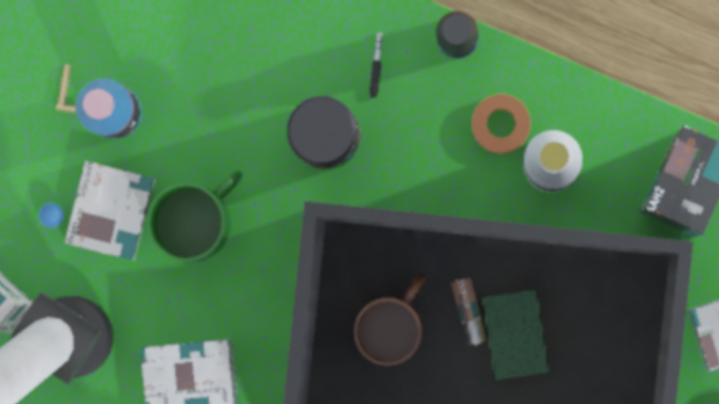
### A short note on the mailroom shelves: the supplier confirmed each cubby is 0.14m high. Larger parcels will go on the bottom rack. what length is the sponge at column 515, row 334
0.09m

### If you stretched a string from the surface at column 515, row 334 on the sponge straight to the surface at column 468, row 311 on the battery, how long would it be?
0.06m

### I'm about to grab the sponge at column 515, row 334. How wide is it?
0.06m

